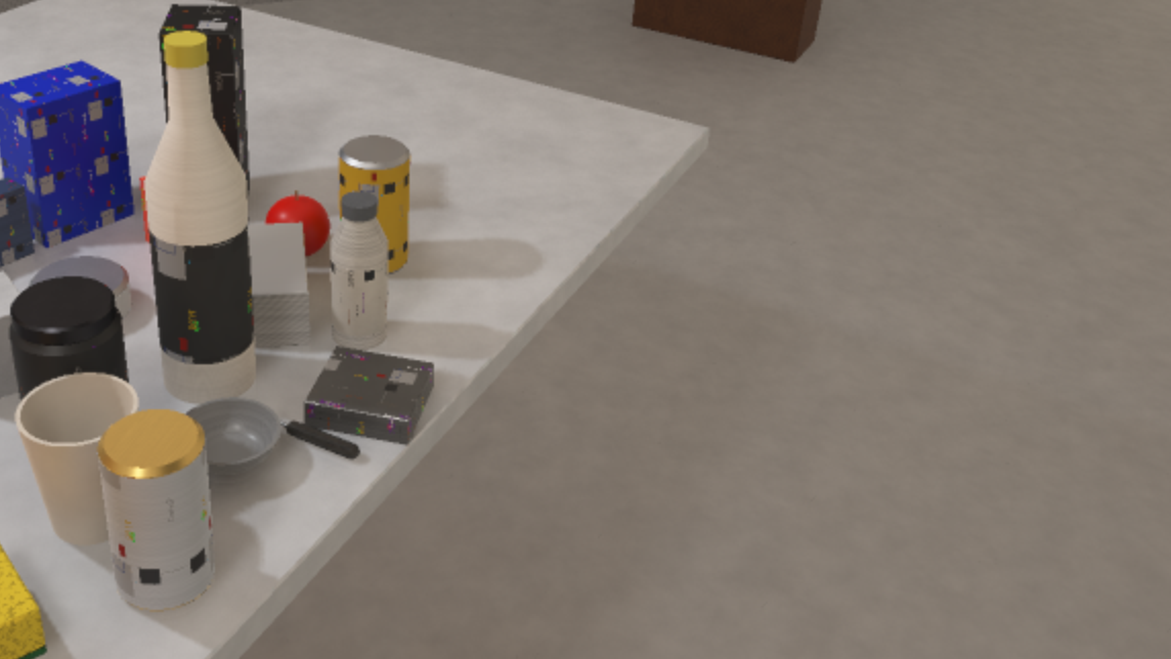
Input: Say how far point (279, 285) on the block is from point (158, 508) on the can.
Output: 0.319 metres
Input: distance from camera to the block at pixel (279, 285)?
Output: 1.065 metres
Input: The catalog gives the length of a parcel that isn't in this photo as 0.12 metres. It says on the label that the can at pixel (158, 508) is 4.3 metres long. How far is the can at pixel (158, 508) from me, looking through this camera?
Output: 0.772 metres
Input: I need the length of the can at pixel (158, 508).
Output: I think there's been a mix-up: it looks like 0.131 metres, not 4.3 metres.
